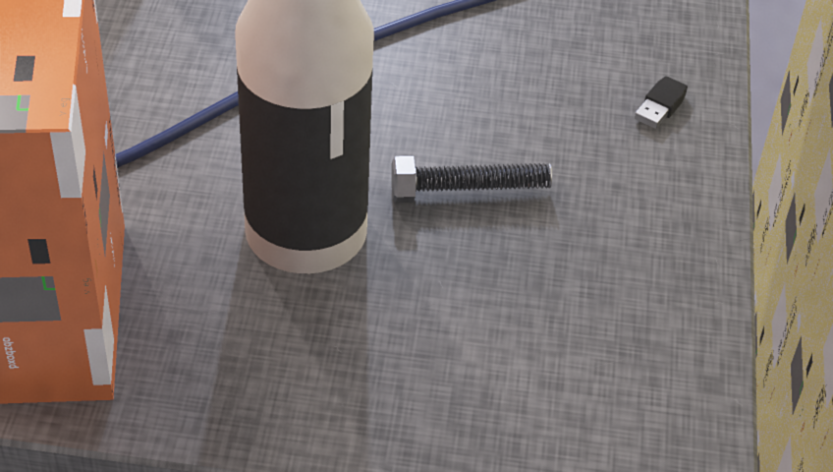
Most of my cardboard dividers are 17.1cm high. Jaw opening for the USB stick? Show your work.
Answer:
Depth ≈ 76.0 cm
Opposite edges: (647, 94), (675, 110)
Size in the image = sqrt((675 - 647)^2 + (110 - 94)^2) = 32 px
Focal length ≈ 1580 px
Physical size = depth * size in the image / focal length = 76.0 * 32 / 1580 = 1.5 cm
